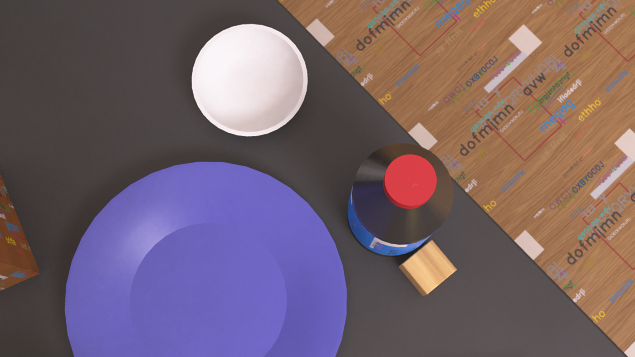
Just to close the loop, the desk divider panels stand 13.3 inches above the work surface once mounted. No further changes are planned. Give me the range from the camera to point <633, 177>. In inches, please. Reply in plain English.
Its depth is about 63.5 inches.
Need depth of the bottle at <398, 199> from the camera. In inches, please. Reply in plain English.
Looks like 22.5 inches.
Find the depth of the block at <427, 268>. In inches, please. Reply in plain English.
That's 27.2 inches.
